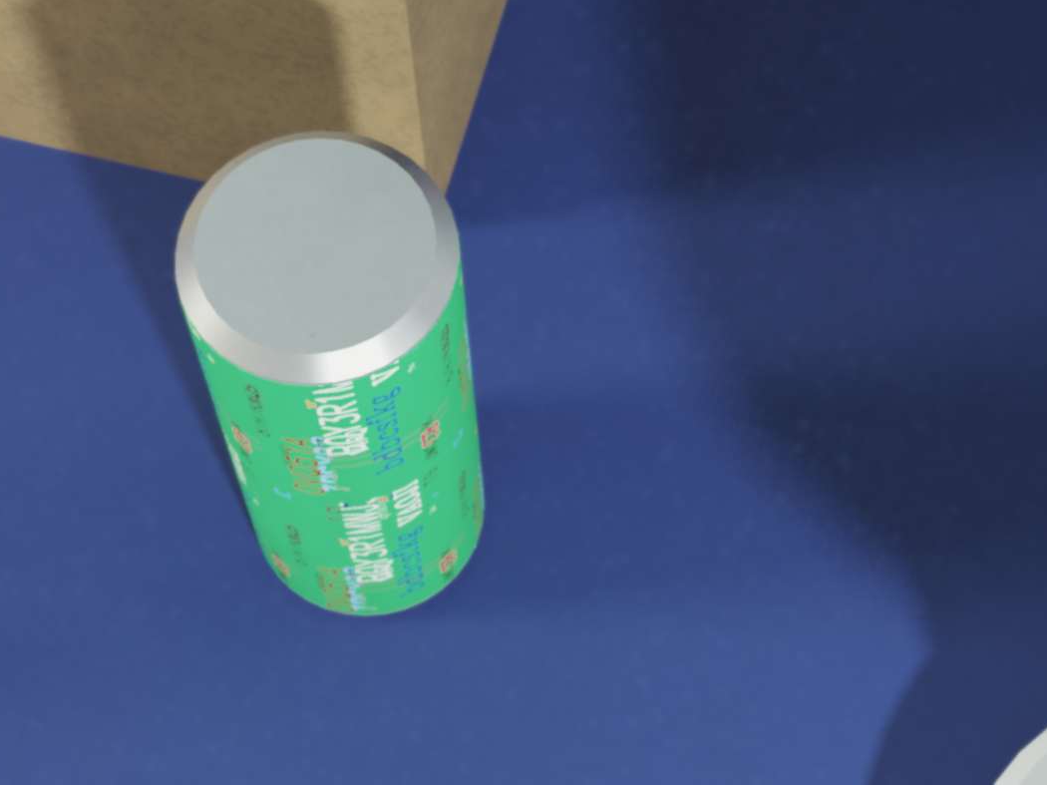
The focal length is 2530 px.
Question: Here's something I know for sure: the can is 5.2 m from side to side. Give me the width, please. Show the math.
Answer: 5.2 m can't be right, so I'll go by the picture.
Distance from the camera ≈ 49.0 cm
Edges: (208, 386), (469, 360)
Size in pixels = √((469 - 208)² + (386 - 360)²) = 262 px
True size = distance from the camera · size in pixels / focal length = 49.0 · 262 / 2530 = 5.1 cm
